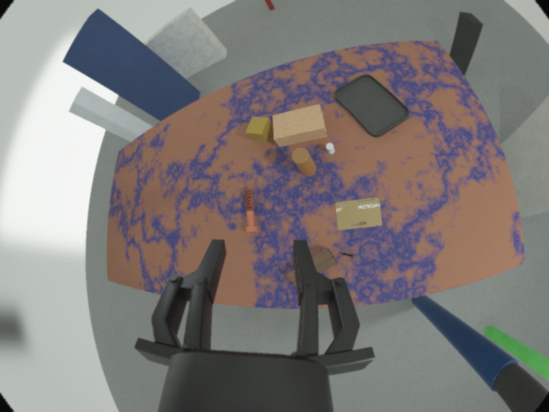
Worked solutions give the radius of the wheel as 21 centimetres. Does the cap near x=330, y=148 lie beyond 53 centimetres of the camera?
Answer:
no
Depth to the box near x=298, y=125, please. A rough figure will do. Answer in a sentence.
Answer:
Its depth is about 41 centimetres.
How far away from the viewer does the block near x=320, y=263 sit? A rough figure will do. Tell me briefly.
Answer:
Estimated at 36 centimetres.
